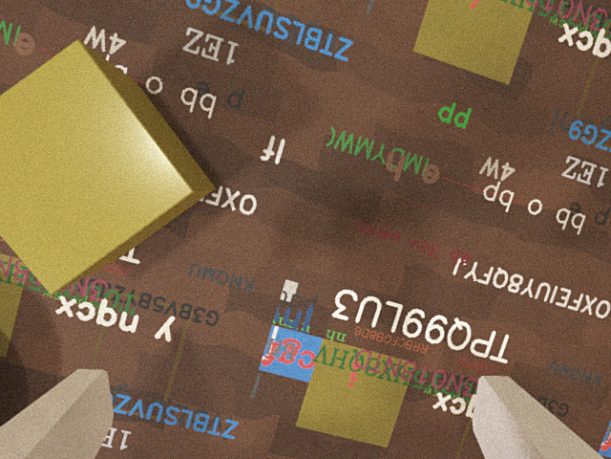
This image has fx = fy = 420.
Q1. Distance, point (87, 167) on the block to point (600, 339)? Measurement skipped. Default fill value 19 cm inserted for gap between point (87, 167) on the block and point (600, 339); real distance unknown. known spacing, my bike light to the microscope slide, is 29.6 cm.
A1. Going straight from point (87, 167) on the block to point (600, 339) covers 22.7 cm.

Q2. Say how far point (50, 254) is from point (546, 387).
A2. The distance from point (50, 254) to point (546, 387) is 21.3 cm.

